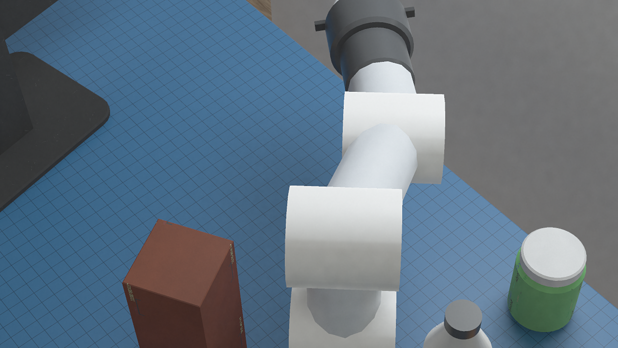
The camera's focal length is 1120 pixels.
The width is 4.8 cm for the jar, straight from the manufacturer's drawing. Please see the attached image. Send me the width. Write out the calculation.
Real size = 4.8 cm (as stated)
So the width is 4.8 cm.
